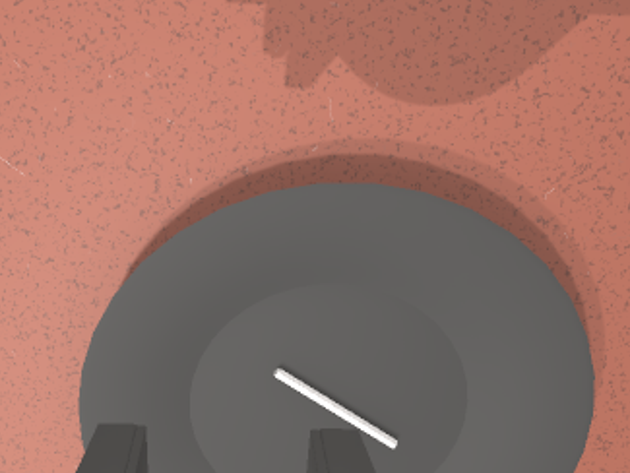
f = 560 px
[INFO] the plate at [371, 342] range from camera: 24.3 centimeters
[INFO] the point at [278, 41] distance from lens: 20.2 centimeters
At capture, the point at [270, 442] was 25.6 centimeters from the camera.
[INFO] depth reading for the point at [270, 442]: 25.6 centimeters
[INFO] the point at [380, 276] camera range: 23.1 centimeters
